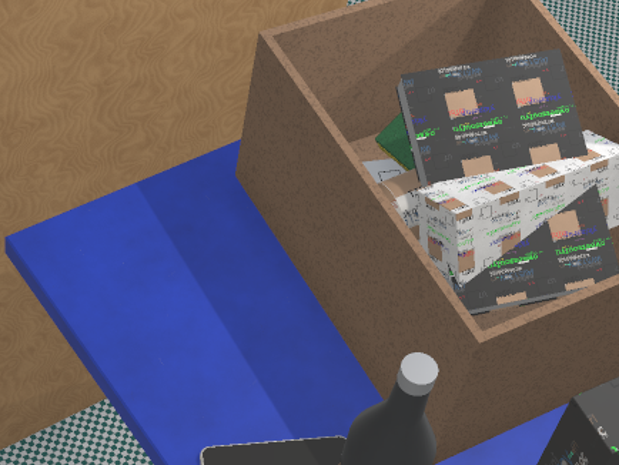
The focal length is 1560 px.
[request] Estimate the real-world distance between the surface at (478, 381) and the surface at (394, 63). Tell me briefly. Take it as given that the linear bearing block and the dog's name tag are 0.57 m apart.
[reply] Straight line: 0.42 m.
